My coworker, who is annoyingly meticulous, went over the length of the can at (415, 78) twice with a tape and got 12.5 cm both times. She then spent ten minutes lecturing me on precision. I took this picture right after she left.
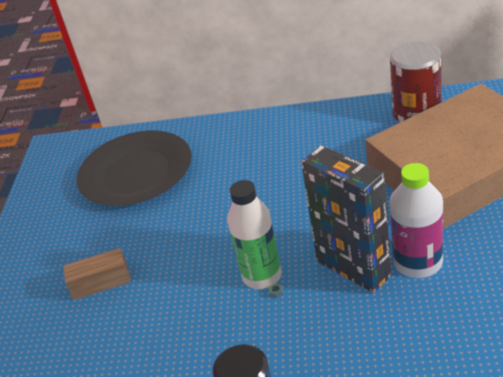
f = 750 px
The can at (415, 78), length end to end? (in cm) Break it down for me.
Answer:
True span = 12.5 cm (your figure)
No estimate is needed, so the answer is 12.5 cm.
